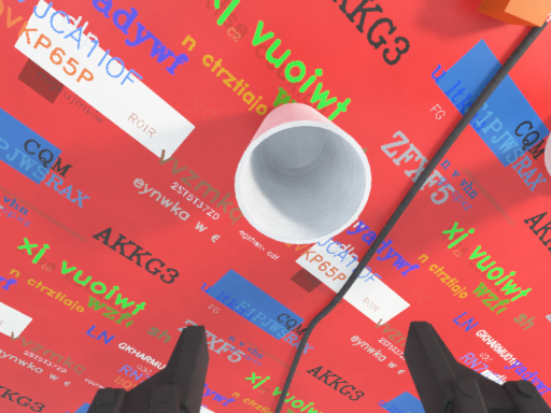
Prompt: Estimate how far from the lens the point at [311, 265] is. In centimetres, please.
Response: The depth at the point at [311, 265] is 36.9 centimetres.

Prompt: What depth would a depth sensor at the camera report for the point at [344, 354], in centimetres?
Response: Along the camera's viewing axis, the point at [344, 354] is 43.3 centimetres out.

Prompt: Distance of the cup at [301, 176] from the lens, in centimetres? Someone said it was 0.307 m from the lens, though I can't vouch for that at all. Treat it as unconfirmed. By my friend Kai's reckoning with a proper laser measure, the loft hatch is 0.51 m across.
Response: The camera is separated from the cup at [301, 176] by 30.2 centimetres.

